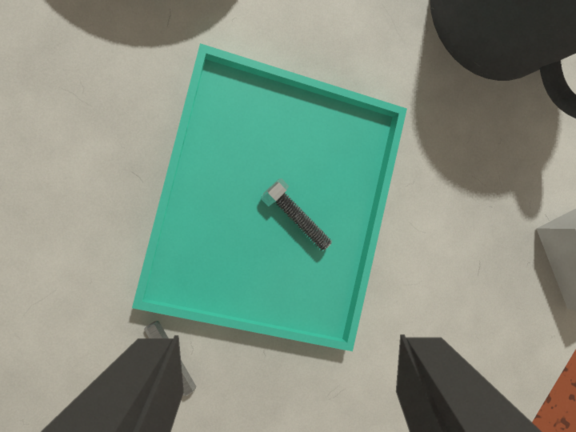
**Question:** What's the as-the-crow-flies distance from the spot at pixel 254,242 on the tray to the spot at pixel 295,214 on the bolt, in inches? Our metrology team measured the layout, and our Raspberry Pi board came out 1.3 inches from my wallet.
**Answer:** 1 inch

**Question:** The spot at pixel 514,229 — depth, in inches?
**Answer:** 10.1 inches

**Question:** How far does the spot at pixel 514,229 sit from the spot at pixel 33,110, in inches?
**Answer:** 10.1 inches

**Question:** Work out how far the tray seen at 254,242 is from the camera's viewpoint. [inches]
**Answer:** 8.8 inches

